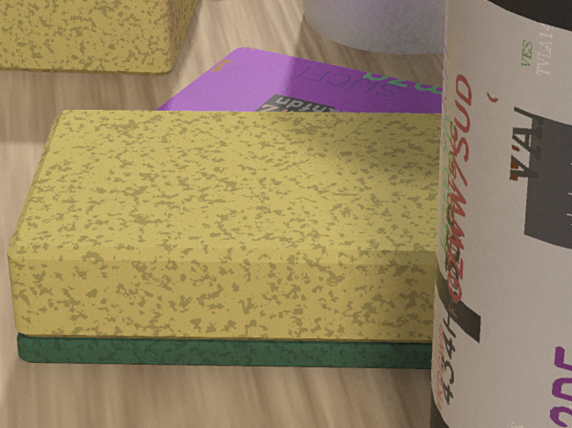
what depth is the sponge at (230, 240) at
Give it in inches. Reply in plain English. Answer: 13.4 inches or so.
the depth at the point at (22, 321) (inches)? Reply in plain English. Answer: The camera is 13.7 inches from the point at (22, 321).
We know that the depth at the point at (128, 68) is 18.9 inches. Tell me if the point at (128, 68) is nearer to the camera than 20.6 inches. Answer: yes
